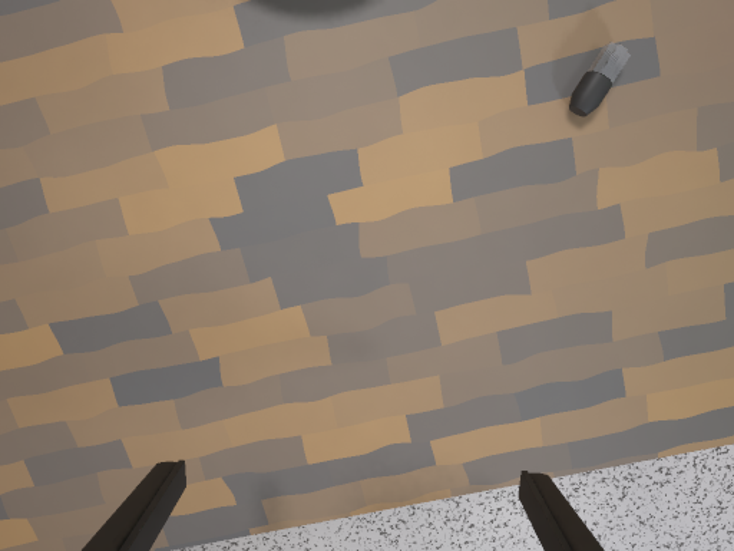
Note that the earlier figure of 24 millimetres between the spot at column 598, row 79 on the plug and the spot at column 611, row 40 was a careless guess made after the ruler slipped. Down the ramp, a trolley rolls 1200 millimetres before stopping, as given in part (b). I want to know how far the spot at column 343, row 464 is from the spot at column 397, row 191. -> 166 millimetres
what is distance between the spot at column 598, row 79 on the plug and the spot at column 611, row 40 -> 27 millimetres
